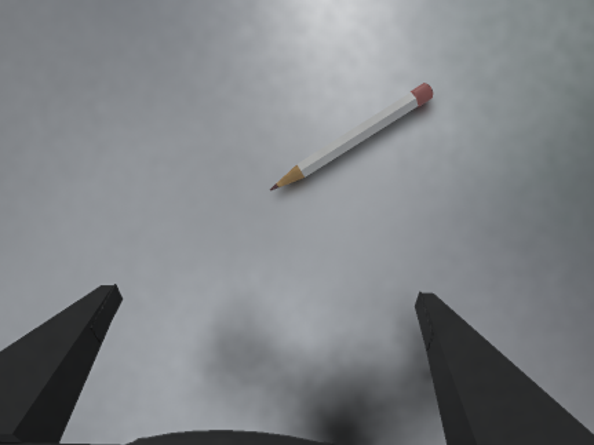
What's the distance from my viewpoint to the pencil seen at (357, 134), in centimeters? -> 17.2 cm
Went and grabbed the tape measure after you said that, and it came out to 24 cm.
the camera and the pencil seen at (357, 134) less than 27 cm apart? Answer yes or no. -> yes
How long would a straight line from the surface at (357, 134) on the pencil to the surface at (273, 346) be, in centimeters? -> 14.6 cm
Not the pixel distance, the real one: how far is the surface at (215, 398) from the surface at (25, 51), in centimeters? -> 39.1 cm
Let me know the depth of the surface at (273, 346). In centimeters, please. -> 21.8 cm
